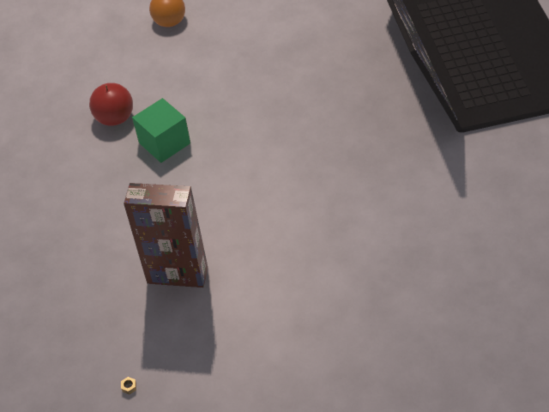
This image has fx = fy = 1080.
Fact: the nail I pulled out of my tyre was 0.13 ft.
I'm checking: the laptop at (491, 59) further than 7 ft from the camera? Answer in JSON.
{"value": false}

